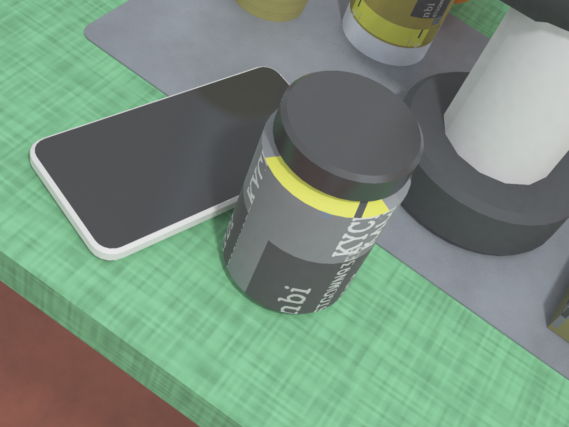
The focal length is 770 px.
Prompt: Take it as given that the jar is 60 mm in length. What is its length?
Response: 60 mm

